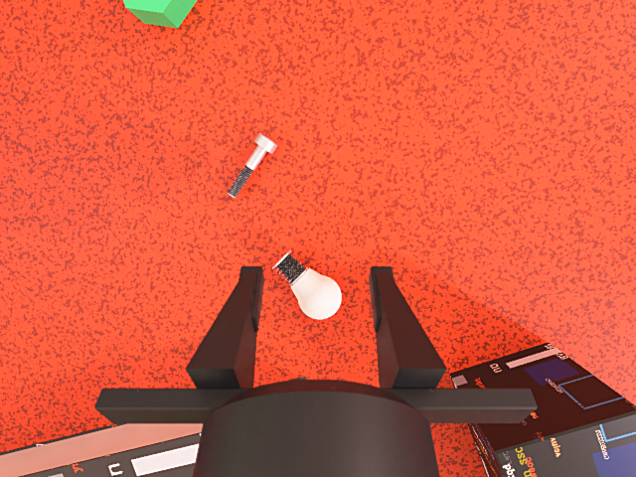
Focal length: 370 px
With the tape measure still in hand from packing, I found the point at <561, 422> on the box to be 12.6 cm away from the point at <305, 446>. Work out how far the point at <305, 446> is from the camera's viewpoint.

7.3 cm

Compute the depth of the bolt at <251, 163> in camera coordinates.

19.4 cm

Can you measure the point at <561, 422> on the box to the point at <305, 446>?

12.6 cm

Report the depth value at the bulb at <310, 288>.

18.7 cm

